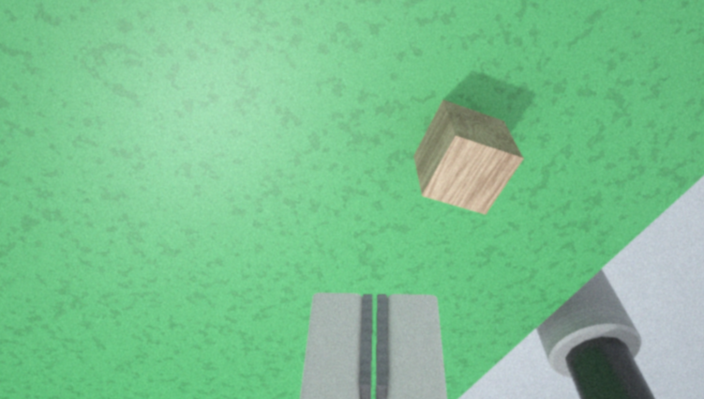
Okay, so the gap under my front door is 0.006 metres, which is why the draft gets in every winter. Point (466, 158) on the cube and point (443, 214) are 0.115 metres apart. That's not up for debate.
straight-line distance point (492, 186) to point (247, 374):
0.412 metres.
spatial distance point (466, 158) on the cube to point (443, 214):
0.115 metres.
